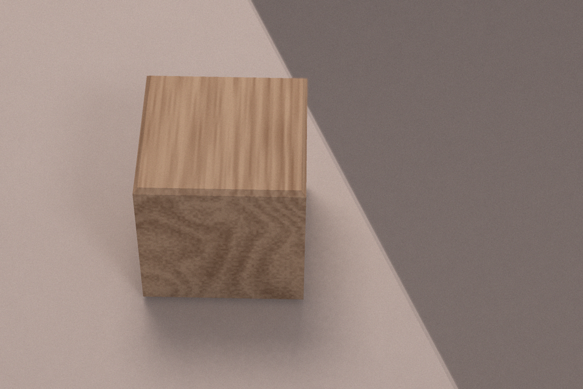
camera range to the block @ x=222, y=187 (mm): 405
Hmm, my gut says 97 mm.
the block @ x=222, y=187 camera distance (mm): 405
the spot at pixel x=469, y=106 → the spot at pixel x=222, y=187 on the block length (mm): 1463
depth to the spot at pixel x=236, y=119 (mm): 423
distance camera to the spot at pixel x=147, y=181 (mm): 406
